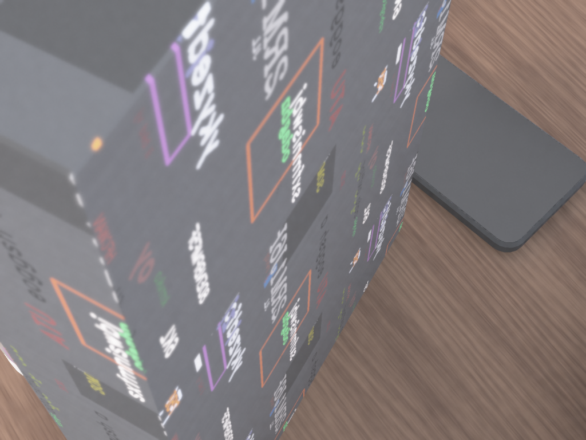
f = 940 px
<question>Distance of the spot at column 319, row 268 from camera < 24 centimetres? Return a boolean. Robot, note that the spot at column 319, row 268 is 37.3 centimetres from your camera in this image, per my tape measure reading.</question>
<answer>False.</answer>
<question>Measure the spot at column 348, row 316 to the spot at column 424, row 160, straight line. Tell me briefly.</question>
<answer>Straight line: 10.8 centimetres.</answer>
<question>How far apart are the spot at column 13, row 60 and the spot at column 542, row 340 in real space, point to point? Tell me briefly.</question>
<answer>Straight line: 39.3 centimetres.</answer>
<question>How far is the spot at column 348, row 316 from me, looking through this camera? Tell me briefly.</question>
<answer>The depth is 50.1 centimetres.</answer>
